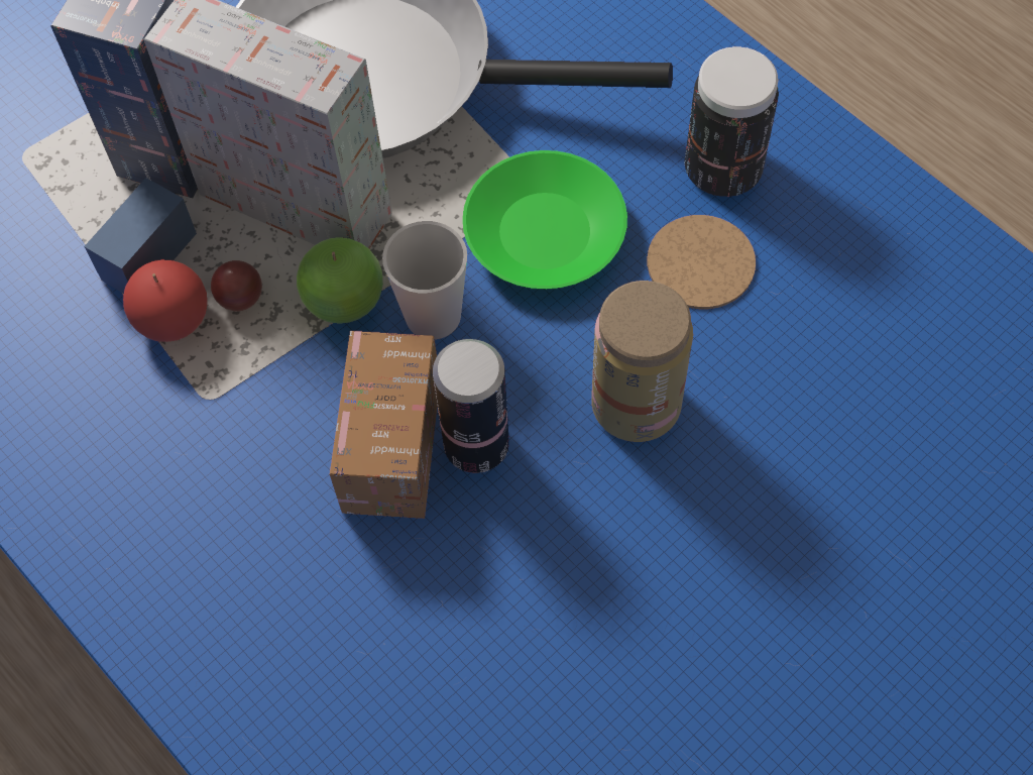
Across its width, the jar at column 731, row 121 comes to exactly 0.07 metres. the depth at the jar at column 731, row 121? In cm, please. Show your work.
Real span ~ 7.0 cm (your figure)
Edges: (691, 115), (771, 128)
Span in the image = sqrt((771 - 691)**2 + (128 - 115)**2) = 81 px
Focal length ~ 1530 px
Distance from the camera = focal length * real span / span in the image = 1530 * 7.0 / 81 = 132.2 cm
